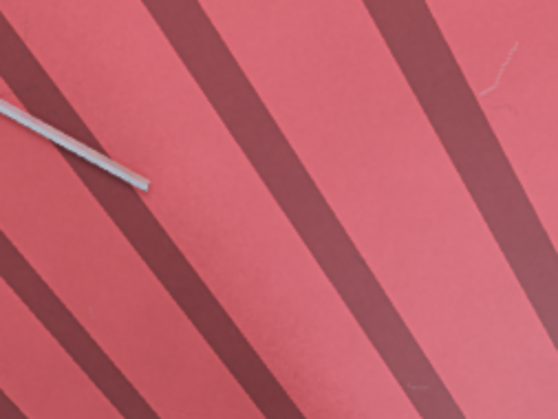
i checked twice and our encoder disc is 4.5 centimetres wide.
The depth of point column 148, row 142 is 17.4 centimetres.
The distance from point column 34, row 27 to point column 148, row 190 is 4.8 centimetres.
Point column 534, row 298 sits 18.5 centimetres from the camera.
